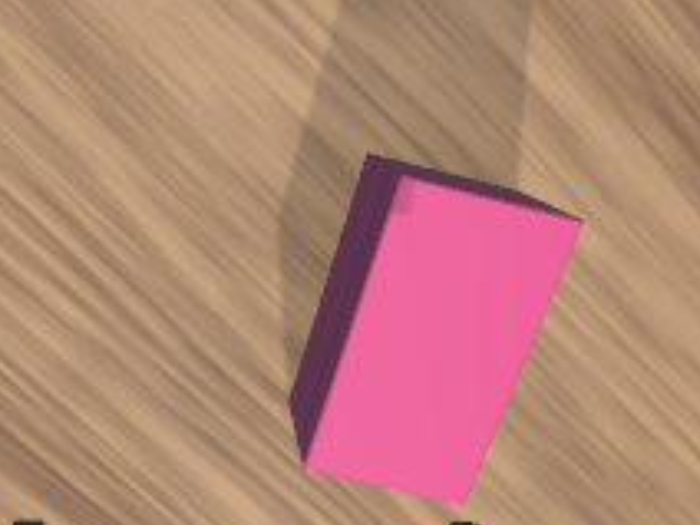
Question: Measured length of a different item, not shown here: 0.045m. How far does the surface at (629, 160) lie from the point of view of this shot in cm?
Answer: It's roughly 23.6 cm from the lens.

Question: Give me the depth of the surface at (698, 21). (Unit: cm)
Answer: 23 cm from the camera.

